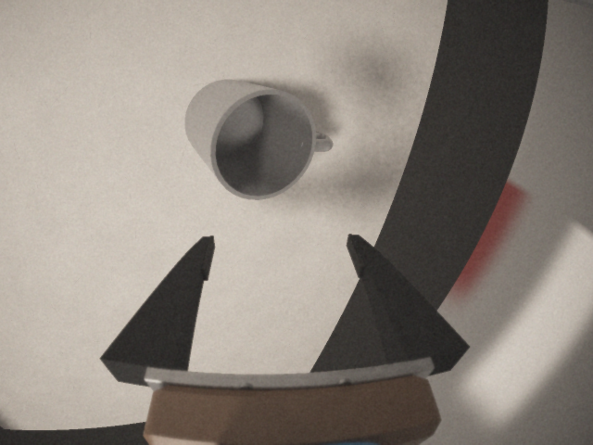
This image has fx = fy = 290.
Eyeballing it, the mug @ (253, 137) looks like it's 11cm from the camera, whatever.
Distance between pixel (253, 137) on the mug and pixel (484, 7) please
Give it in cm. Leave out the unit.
267.6

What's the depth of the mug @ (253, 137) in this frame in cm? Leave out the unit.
24.4

